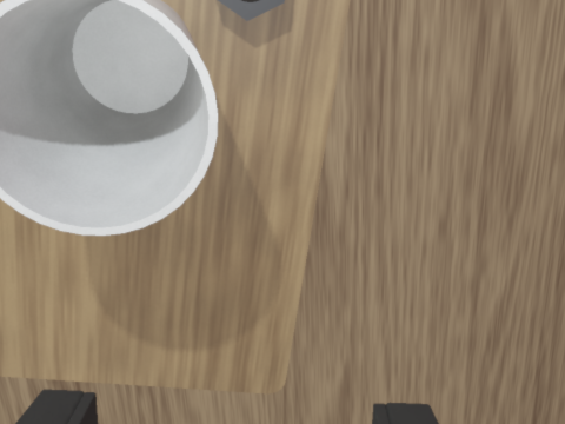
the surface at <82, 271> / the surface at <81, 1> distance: 157 mm.
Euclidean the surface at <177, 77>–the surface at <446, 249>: 177 mm.
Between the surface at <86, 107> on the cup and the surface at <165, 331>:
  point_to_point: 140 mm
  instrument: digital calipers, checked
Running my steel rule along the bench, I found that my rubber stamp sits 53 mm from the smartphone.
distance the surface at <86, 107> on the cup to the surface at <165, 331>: 140 mm.
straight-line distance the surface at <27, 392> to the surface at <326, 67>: 256 mm.
